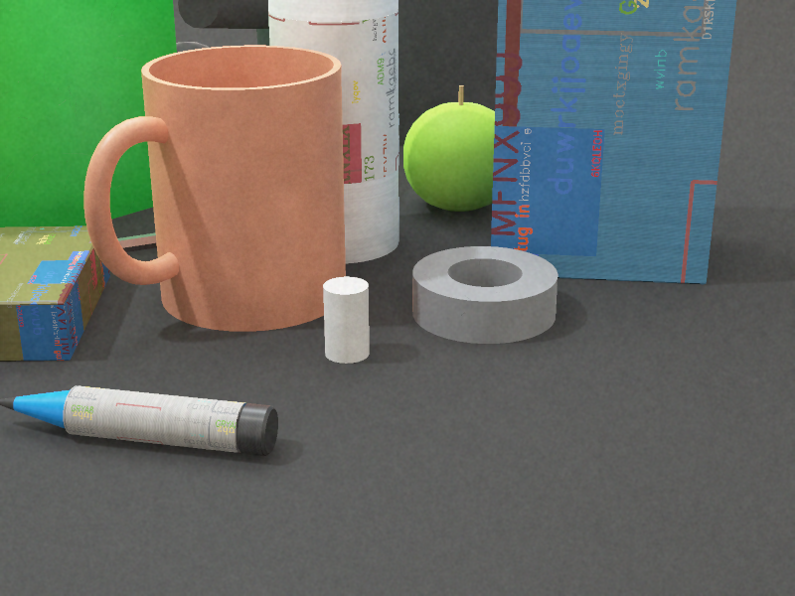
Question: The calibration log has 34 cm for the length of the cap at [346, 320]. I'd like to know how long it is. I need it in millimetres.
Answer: It looks closer to 34 mm, so I'd double-check that 34 cm.

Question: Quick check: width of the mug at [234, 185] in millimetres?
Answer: Around 108 mm.

